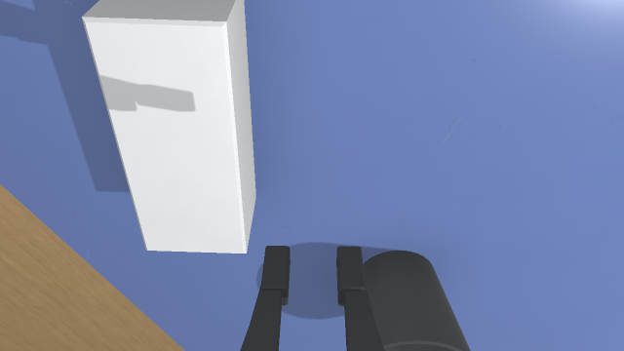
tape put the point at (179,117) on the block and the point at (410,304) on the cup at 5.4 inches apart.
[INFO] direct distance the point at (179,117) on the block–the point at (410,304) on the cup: 5.4 inches
